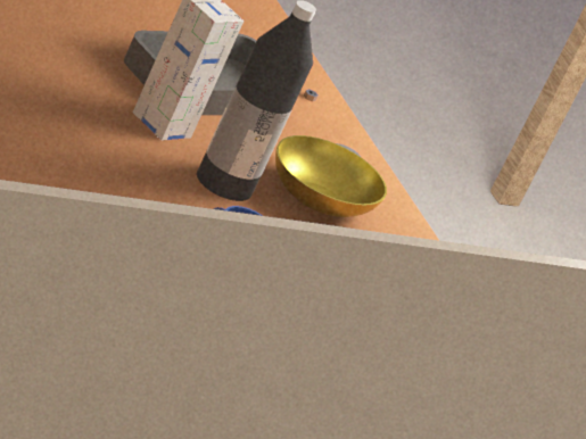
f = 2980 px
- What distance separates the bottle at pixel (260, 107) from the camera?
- About 426 cm.
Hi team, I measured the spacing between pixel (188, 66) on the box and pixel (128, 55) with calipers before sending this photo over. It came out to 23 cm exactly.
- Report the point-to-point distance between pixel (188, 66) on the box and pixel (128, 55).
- 23 cm.
